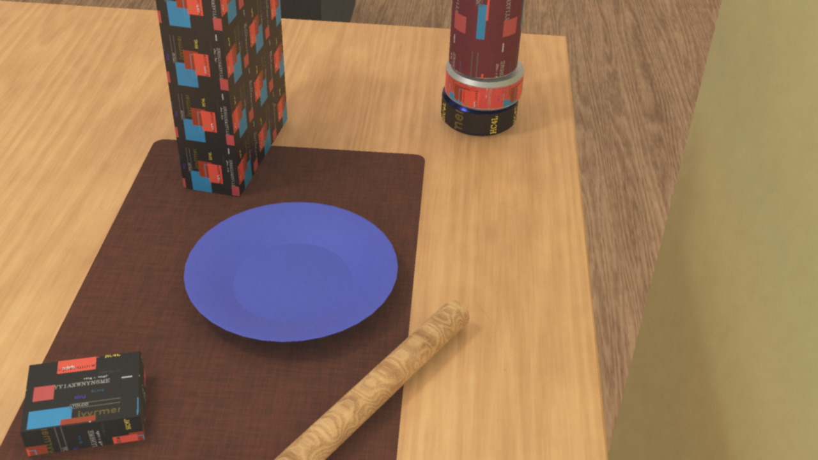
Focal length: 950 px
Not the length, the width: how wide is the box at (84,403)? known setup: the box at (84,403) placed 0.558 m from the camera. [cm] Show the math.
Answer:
Depth = 55.8 cm (as stated)
Edges: (23, 411), (144, 395)
Apparent size = sqrt((144 - 23)^2 + (411 - 395)^2) = 122 px
True size = depth * apparent size / focal length = 55.8 * 122 / 950 = 7.2 cm
